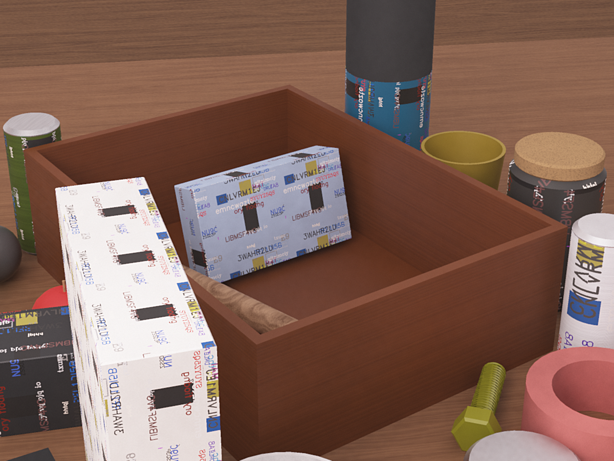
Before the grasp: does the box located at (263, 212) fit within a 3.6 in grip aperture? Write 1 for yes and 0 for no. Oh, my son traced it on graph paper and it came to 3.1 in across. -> 1
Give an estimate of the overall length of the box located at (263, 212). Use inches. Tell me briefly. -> 5.3 in end to end.
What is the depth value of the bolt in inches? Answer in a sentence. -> The camera is 27.1 in from the bolt.
